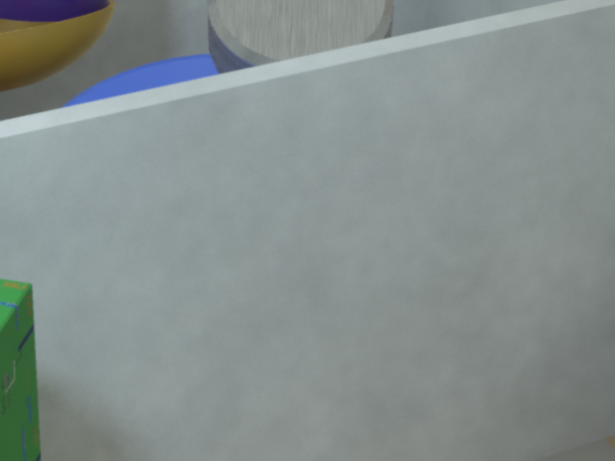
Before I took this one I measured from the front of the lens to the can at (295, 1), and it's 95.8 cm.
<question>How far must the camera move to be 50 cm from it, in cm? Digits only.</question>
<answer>45.8</answer>
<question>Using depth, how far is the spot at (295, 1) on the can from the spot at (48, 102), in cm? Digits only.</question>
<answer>28.6</answer>
